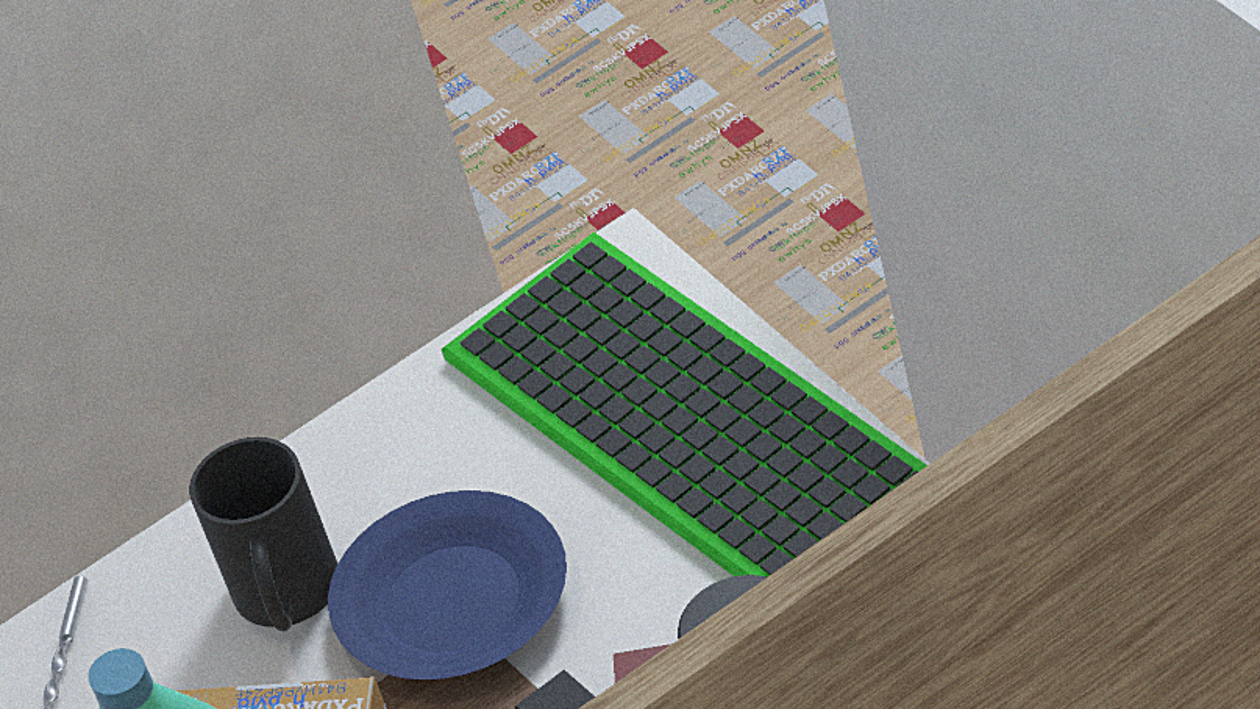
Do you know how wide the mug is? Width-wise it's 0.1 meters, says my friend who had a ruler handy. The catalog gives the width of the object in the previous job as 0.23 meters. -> 0.1 meters.
